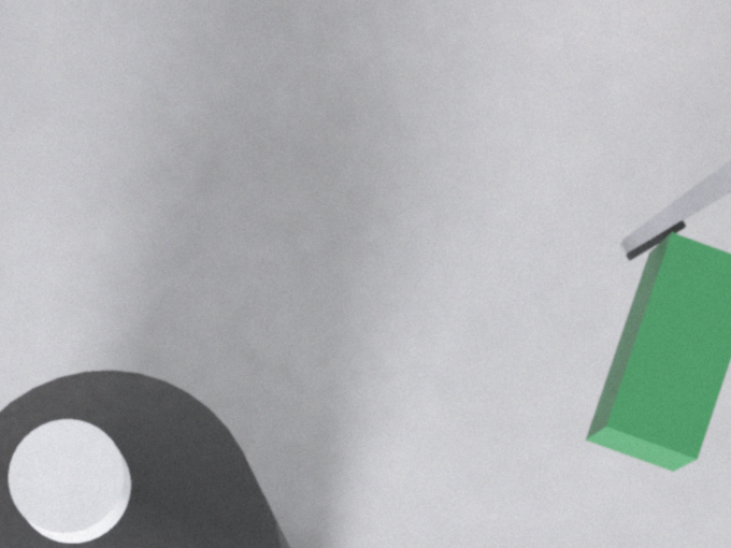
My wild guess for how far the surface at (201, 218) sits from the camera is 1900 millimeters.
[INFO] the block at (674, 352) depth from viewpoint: 1192 millimeters
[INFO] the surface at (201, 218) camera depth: 1358 millimeters
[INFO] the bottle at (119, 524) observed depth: 1040 millimeters
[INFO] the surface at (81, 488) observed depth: 1023 millimeters
